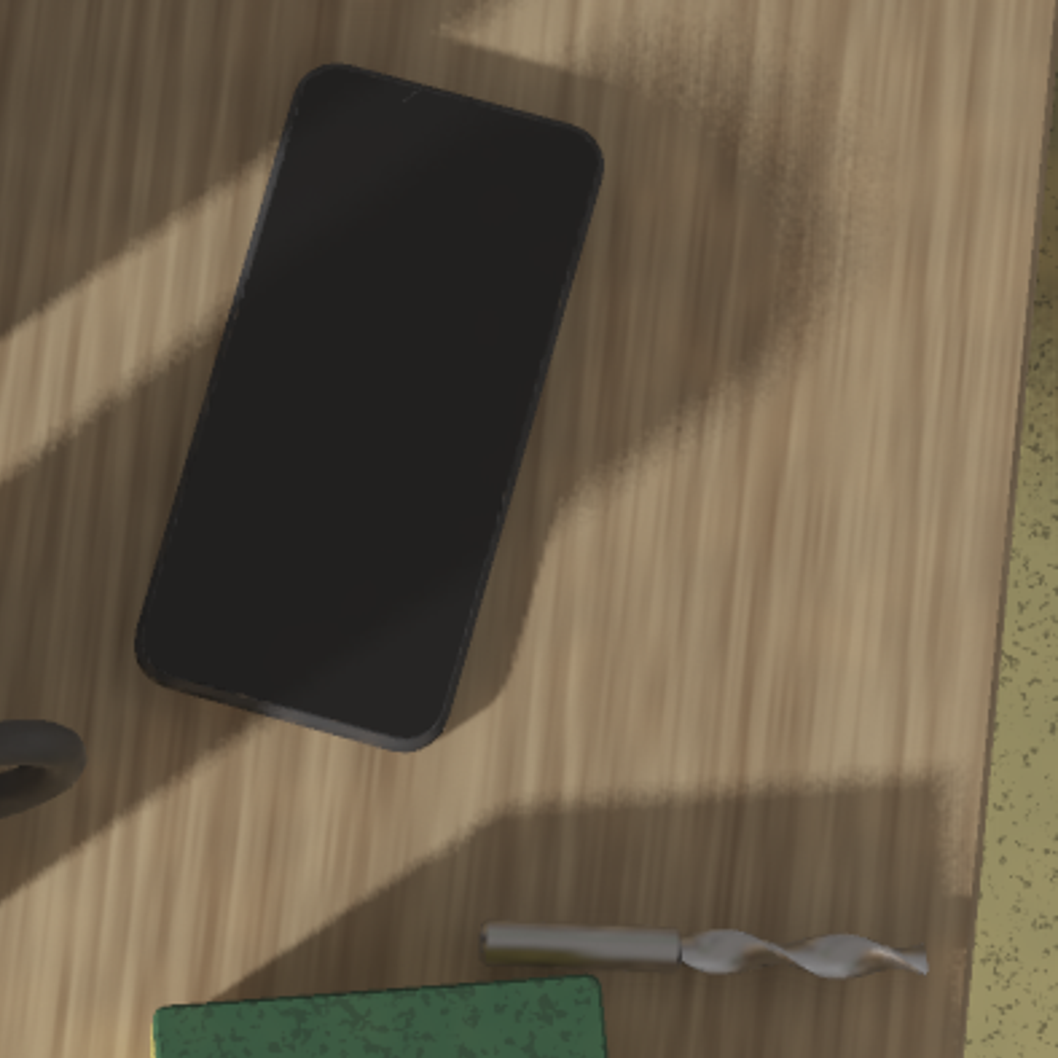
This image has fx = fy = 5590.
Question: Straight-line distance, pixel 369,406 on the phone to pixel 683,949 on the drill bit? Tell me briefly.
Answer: Approximately 14 centimeters.

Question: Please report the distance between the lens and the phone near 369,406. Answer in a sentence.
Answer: It's roughly 128 centimeters from the lens.

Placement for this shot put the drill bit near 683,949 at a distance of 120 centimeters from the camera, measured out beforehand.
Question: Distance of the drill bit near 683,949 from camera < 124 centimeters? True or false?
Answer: true

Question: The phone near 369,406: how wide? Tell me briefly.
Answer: 7 centimeters wide.

